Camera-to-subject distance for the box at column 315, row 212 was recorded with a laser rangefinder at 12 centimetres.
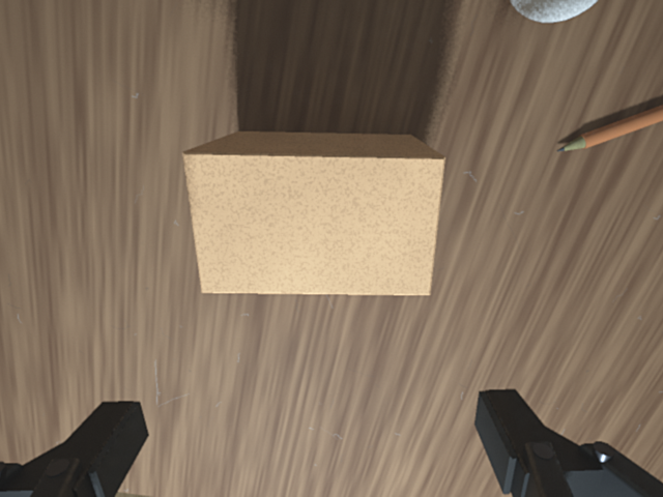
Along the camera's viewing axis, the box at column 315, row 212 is 12 centimetres out.
